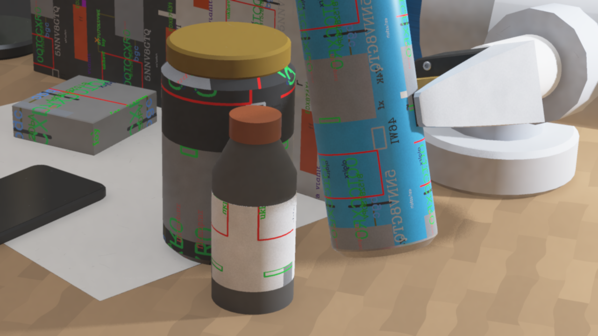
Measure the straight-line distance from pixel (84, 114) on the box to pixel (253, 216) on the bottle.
Around 295 millimeters.
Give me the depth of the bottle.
Around 785 millimeters.
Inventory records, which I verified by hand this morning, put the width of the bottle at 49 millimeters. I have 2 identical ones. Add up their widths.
98 millimeters.
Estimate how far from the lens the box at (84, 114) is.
Around 1045 millimeters.
